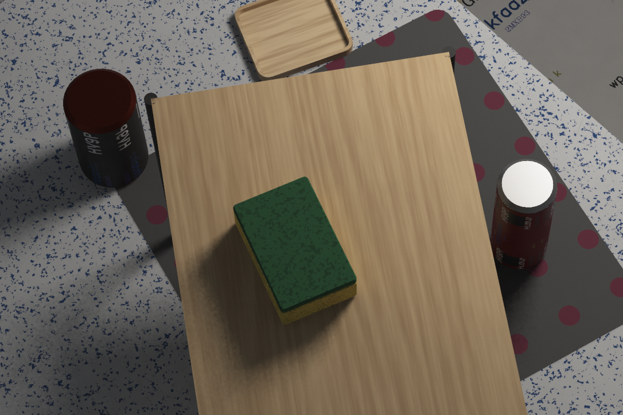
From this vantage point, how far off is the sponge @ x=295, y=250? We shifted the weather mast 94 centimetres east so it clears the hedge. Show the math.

Real span: about 6.7 cm
Opposite edges: (256, 268), (334, 231)
Apparent span = sqrt((334 - 256)^2 + (268 - 231)^2) = 86 px
Focal length: about 2150 px
Depth = focal length * real span / apparent span = 2150 * 6.7 / 86 = 167.5 cm
